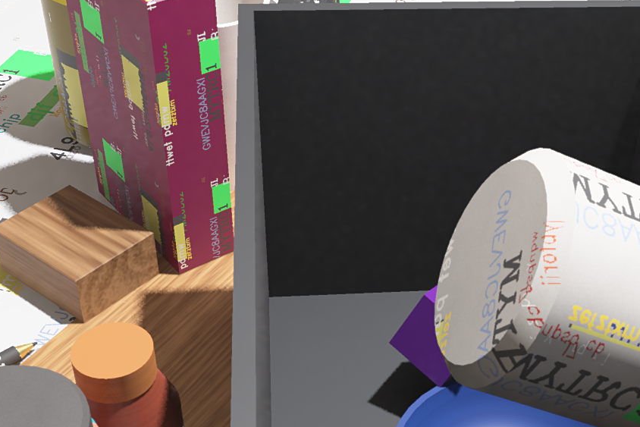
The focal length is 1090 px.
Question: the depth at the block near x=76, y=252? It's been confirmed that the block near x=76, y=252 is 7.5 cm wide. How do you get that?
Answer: Actual span = 7.5 cm, as given
Opposite edges: (19, 213), (135, 288)
Span in the image = √((135 − 19)² + (288 − 213)²) = 138 px
Depth = focal length × actual span / span in the image = 1090 × 7.5 / 138 = 59.2 cm
